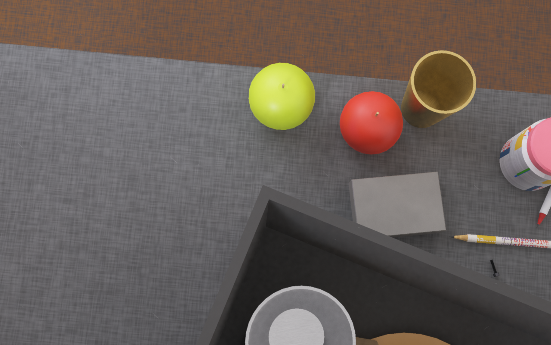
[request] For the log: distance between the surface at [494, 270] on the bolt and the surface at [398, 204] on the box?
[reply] About 0.137 m.
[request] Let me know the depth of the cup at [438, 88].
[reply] About 0.831 m.
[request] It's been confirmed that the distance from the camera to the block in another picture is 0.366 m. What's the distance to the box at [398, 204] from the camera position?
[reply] About 0.8 m.
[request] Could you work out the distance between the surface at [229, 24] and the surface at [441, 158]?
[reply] About 1.109 m.
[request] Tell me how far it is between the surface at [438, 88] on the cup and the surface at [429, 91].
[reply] About 0.018 m.
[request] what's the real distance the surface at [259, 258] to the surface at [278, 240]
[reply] About 0.03 m.
